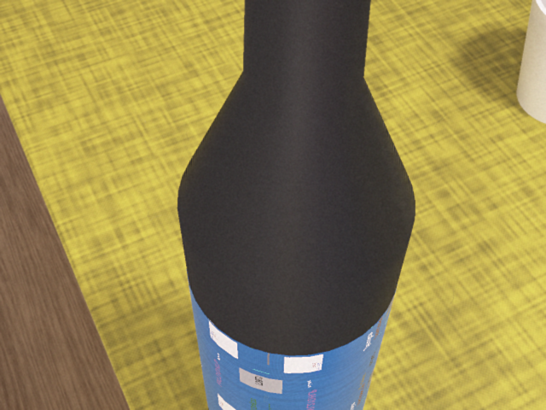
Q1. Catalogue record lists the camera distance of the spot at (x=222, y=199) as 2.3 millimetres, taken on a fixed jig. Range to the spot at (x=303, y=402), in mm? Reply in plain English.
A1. The depth is 276 millimetres.

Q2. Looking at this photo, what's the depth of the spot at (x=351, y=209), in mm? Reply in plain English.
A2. Its depth is about 204 millimetres.

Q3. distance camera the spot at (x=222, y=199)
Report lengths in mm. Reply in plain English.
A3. That 2.3 millimetres doesn't fit this picture. I'd estimate 210 millimetres.

